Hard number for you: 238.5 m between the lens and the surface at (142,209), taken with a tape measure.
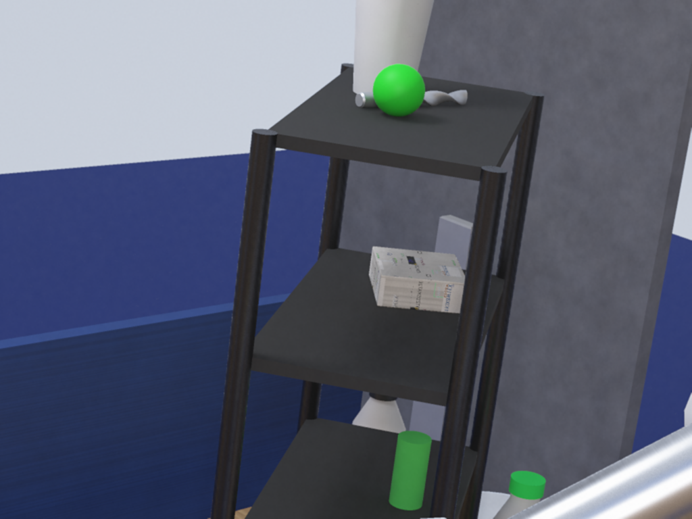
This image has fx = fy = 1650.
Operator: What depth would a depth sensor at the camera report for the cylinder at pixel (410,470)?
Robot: ~53.5 inches
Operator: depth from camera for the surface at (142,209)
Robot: It looks closer to 238.5 inches, so I'd double-check that 238.5 m.
